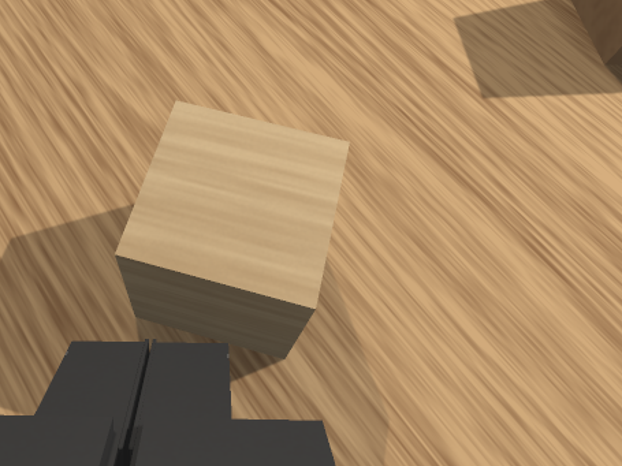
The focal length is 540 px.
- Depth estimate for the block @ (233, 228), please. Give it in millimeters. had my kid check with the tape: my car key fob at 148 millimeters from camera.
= 101
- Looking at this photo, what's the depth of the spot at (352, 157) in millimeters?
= 159
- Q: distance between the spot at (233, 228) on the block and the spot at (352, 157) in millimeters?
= 67
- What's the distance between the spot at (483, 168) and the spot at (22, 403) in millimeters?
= 136
